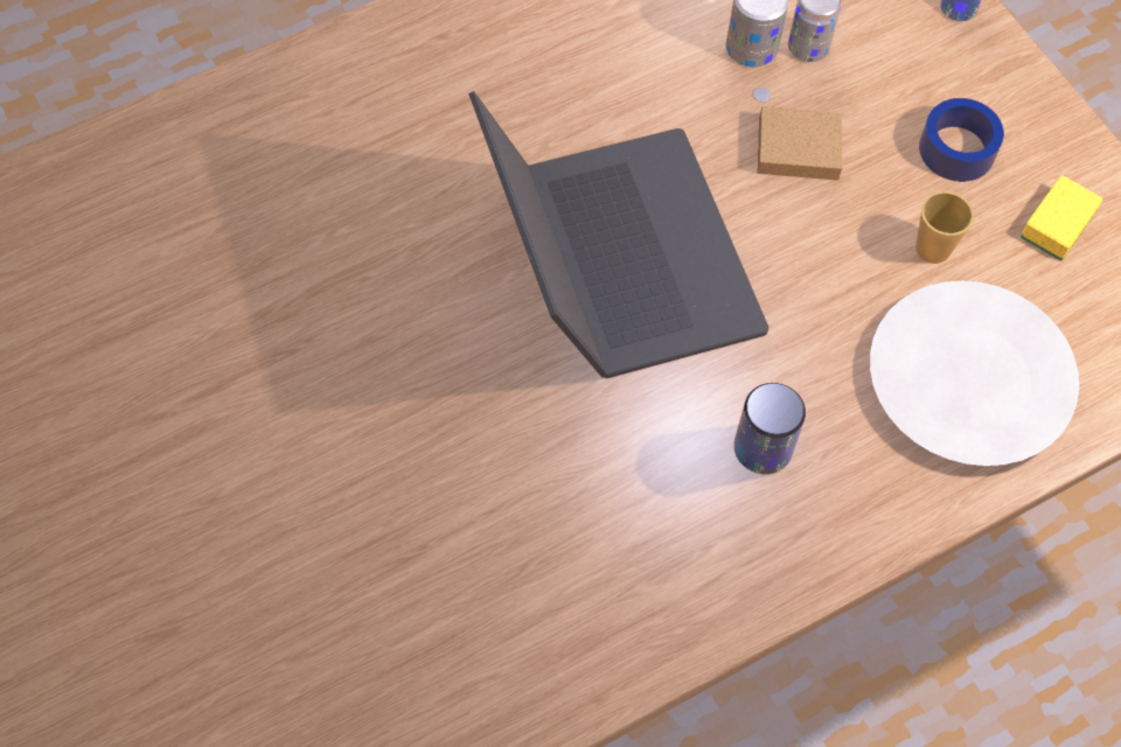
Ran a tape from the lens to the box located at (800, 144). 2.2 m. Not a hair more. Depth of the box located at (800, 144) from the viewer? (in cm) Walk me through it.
Depth ≈ 220.0 cm (as stated)
Answer: 220.0 cm
